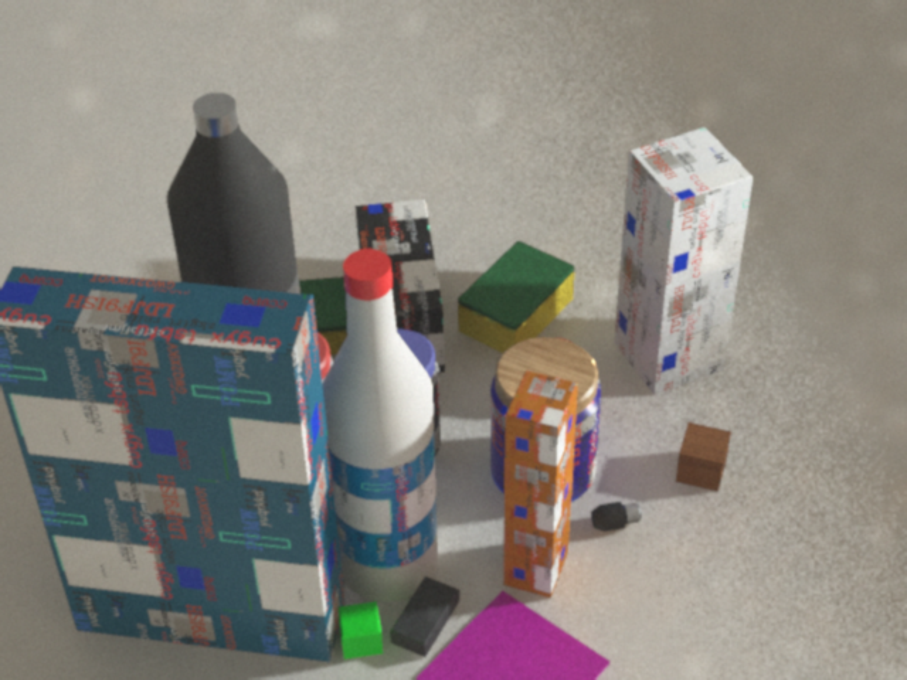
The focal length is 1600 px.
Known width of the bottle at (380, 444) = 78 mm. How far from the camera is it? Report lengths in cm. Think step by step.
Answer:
Actual size ≈ 7.8 cm (given)
Edges: (328, 430), (432, 419)
Apparent size = √((432 - 328)² + (430 - 419)²) = 105 px
Depth = focal length · actual size / apparent size = 1600 · 7.8 / 105 = 118.9 cm
